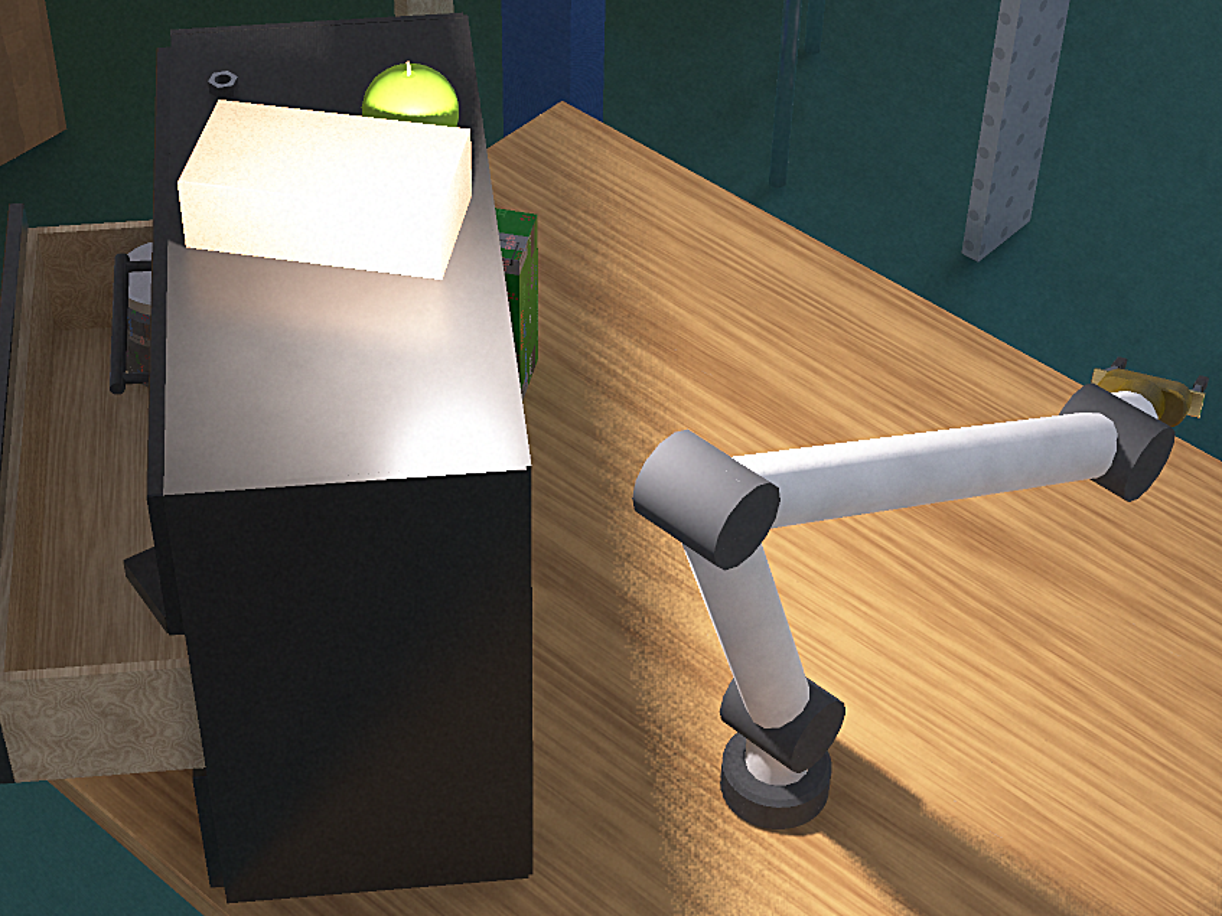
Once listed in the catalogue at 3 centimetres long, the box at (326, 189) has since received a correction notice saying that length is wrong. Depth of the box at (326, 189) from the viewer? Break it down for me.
Actual size ≈ 19.4 cm
Endpoints: (183, 170), (467, 205)
Size in the image = √((467 - 183)² + (205 - 170)²) = 286 px
Focal length ≈ 2400 px
Depth = focal length · actual size / size in the image = 2400 · 19.4 / 286 = 162.8 cm
